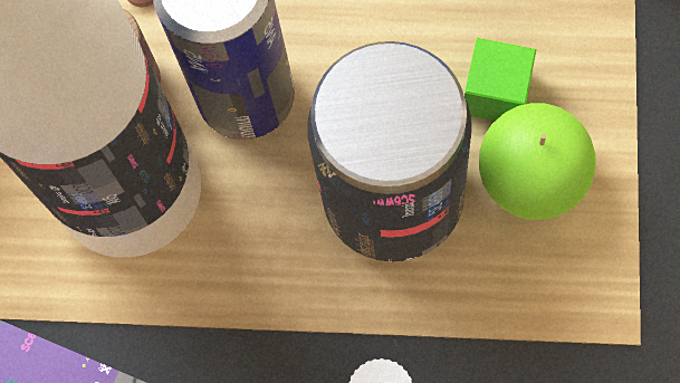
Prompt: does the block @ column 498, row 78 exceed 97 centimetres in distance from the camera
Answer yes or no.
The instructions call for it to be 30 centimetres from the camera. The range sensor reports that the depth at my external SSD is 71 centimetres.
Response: no

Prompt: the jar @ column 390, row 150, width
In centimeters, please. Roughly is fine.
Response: 7 centimetres

